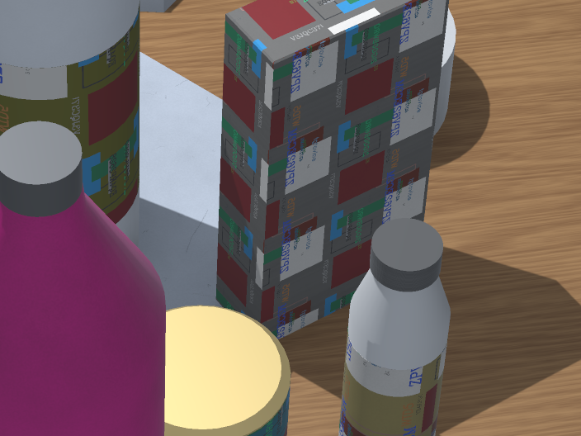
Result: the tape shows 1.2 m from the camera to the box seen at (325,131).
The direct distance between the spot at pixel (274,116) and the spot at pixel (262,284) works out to 0.11 m.
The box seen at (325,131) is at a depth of 1.2 m.
